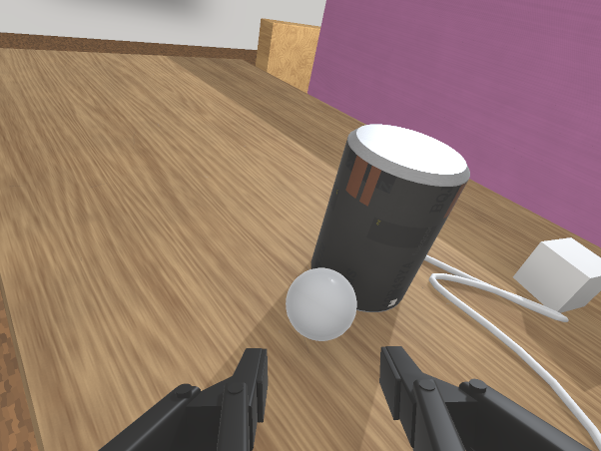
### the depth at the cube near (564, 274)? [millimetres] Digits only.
264

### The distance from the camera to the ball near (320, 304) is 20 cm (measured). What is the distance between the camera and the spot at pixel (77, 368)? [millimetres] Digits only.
183

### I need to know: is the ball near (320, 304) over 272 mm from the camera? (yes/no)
No.

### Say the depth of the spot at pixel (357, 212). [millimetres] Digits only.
211

